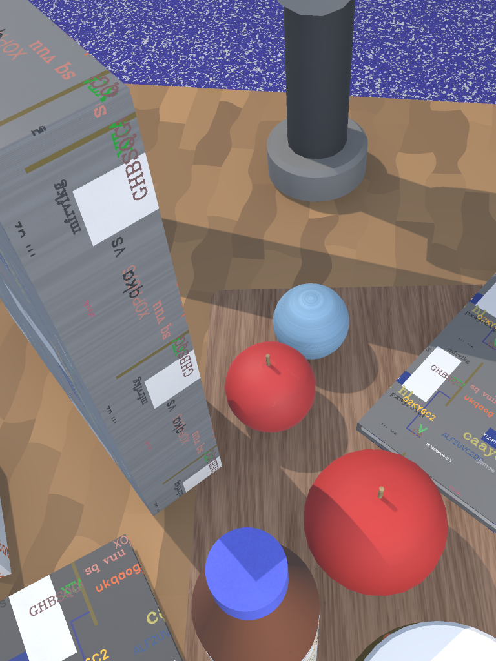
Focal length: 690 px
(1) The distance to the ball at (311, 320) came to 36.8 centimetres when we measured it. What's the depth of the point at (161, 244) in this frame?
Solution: ~22.1 centimetres.
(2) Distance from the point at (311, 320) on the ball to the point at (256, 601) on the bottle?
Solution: ~19.4 centimetres.
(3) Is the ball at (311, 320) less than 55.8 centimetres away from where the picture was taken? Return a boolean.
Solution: True
